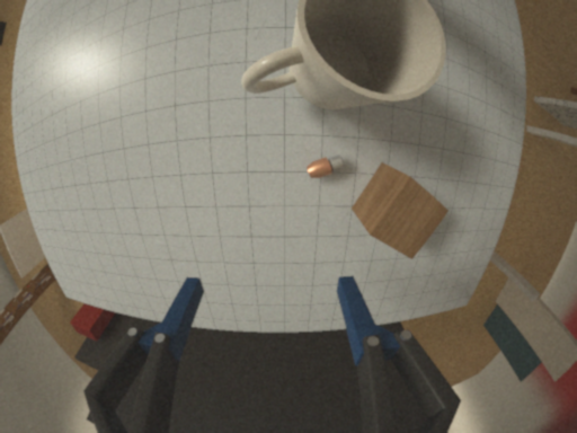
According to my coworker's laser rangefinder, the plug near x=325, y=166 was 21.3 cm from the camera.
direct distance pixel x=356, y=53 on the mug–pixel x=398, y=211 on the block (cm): 16.2
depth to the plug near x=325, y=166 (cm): 21.3
